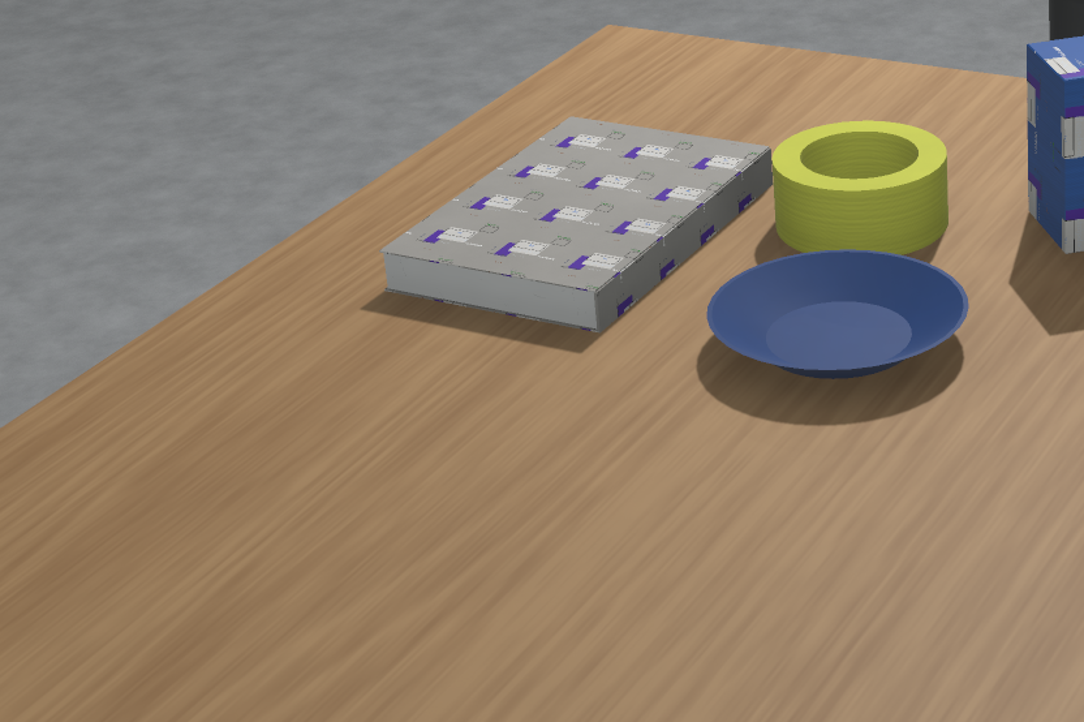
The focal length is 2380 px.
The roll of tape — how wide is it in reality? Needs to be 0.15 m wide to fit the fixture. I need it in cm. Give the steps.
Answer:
Distance ≈ 150.1 cm
Edge pixels: (774, 188), (946, 188)
Size in the image = 946 - 774 = 172 px
True size = distance * size in the image / focal length = 150.1 * 172 / 2380 = 10.8 cm
